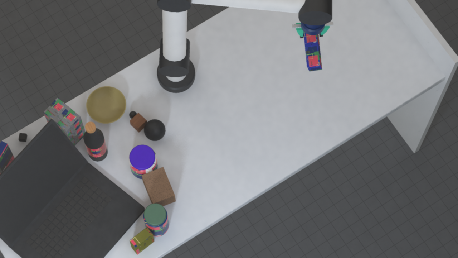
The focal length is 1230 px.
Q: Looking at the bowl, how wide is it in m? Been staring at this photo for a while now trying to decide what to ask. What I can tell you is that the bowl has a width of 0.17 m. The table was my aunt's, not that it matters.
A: 0.17 m
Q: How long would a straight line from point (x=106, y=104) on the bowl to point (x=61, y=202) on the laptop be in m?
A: 0.47 m
